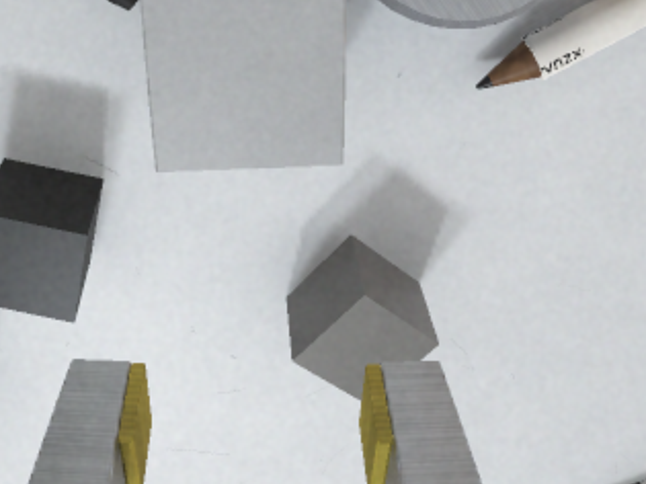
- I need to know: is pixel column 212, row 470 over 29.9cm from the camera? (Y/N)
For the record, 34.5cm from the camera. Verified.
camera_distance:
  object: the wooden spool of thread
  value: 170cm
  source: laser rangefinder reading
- Y
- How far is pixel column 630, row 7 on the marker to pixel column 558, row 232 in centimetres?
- Straight line: 9.3cm.
